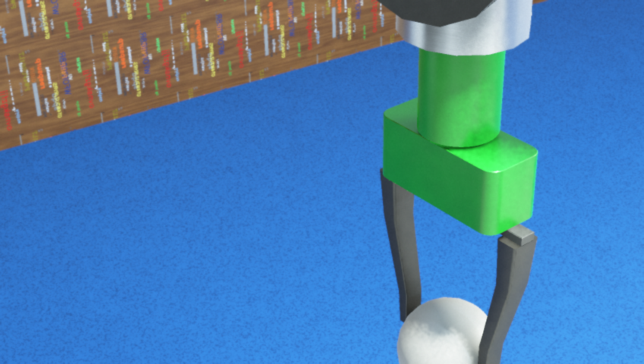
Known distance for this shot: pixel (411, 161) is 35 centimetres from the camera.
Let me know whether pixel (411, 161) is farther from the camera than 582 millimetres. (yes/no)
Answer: No.
